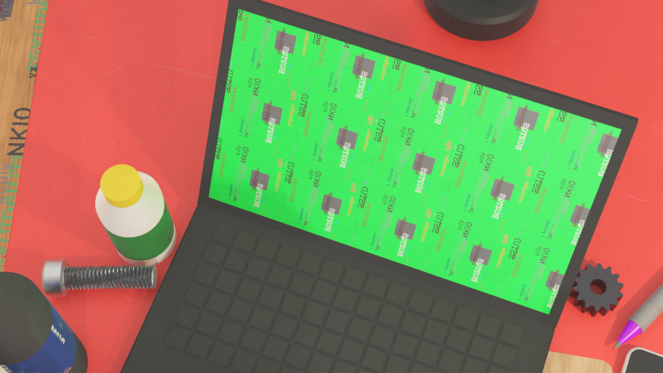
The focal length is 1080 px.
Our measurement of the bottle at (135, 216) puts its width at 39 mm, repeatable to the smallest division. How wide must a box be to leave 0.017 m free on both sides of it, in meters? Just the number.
0.073

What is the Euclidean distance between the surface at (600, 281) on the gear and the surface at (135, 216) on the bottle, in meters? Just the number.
0.293

